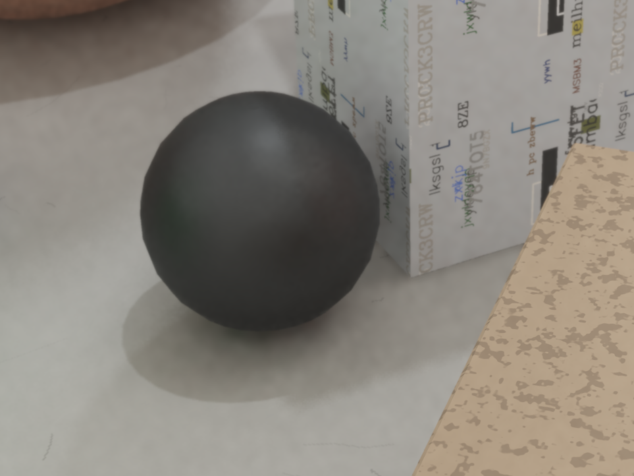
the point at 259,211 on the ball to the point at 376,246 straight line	71 mm
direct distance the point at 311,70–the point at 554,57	71 mm
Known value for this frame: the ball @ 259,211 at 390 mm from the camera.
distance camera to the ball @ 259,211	390 mm
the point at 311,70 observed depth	466 mm
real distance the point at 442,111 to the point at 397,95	11 mm
